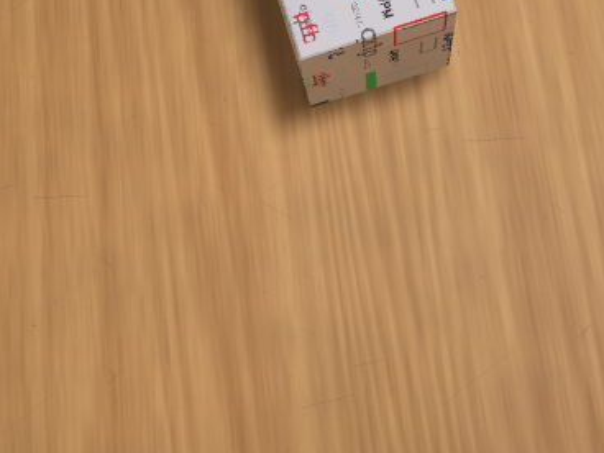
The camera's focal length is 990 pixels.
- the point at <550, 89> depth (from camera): 0.436m
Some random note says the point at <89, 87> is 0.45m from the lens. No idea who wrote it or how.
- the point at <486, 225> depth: 0.426m
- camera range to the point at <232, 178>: 0.44m
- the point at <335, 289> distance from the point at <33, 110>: 0.165m
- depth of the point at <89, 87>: 0.455m
